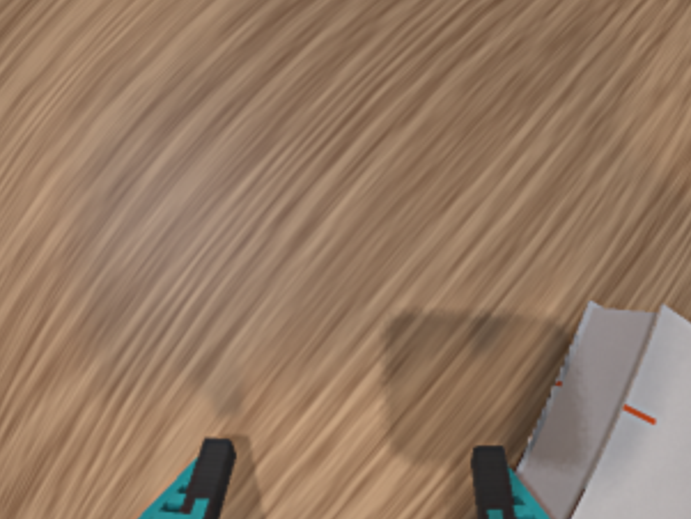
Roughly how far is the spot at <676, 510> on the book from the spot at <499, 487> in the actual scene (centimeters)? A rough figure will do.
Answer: My estimate is 6 cm.
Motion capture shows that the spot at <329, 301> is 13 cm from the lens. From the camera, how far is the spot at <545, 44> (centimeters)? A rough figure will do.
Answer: 14 cm.
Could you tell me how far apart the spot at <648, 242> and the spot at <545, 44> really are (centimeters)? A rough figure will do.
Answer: It comes to 7 cm.
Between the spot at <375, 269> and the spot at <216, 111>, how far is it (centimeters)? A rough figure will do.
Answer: 6 cm
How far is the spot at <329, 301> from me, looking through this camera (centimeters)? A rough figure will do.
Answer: It's 13 cm away.
